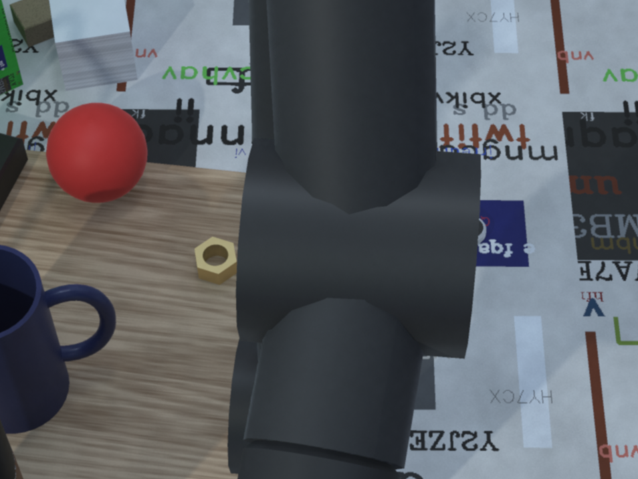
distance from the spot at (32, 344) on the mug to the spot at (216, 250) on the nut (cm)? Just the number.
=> 17.1
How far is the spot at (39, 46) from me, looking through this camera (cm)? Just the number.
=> 109.3
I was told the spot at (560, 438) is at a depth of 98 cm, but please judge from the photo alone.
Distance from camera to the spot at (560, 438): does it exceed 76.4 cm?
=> Yes.
